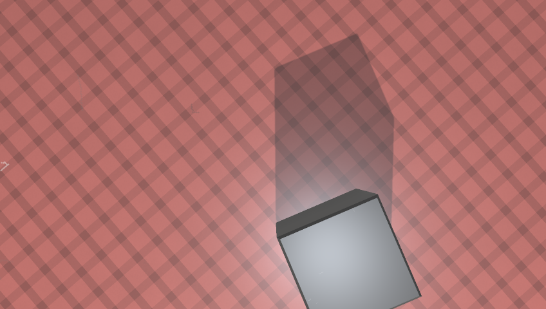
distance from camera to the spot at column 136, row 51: 22.3 centimeters.
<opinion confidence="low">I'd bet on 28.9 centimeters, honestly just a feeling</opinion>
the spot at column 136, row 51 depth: 22.3 centimeters.
